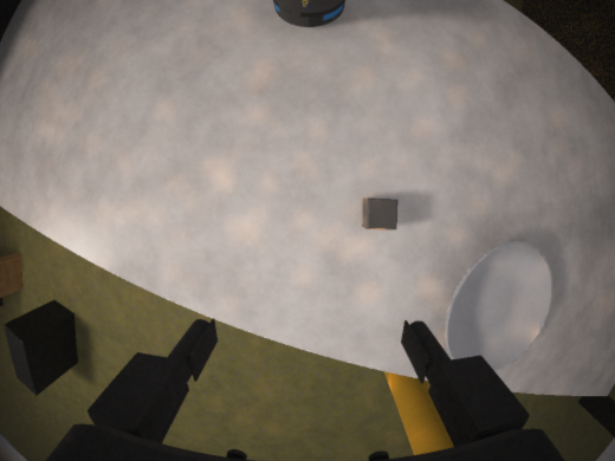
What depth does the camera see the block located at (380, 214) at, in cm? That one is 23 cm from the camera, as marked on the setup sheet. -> 23 cm
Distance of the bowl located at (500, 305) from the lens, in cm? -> 26.1 cm
